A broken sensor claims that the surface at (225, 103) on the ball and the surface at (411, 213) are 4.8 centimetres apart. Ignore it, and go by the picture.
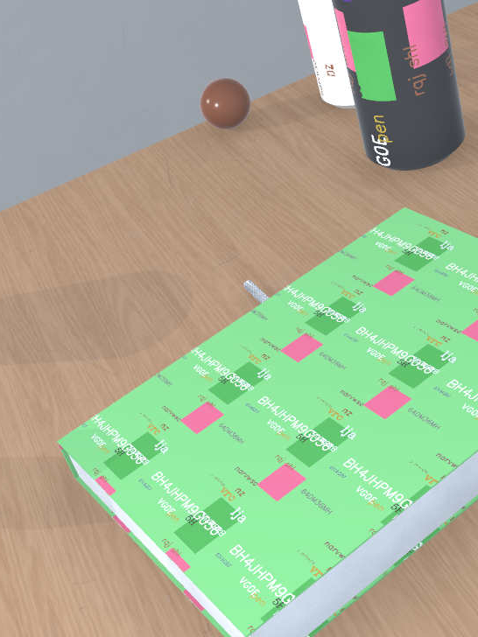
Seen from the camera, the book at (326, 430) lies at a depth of 51 centimetres.
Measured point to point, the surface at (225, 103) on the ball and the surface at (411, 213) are 23.4 centimetres apart.
